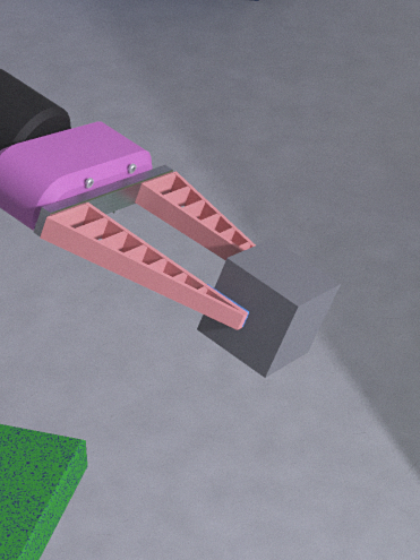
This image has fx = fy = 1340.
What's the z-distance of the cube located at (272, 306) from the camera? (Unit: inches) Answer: roughly 22.4 inches
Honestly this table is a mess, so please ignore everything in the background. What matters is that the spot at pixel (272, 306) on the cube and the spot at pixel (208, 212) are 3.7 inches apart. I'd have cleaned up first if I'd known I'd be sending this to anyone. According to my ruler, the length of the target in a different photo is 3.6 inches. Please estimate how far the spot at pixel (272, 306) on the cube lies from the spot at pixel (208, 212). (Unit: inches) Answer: 3.7 inches
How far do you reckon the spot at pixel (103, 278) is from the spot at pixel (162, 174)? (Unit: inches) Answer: roughly 81.8 inches
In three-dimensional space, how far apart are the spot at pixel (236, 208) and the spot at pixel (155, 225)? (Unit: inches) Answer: roughly 7.4 inches
